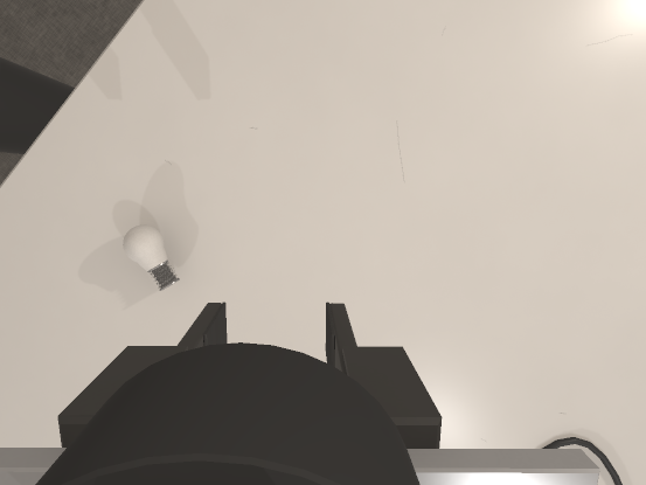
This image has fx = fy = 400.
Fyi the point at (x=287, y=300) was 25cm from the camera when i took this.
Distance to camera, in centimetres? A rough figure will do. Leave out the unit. 25
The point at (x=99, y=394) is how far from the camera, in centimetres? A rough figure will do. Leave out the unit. 8
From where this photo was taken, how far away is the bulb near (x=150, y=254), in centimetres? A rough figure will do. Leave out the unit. 22
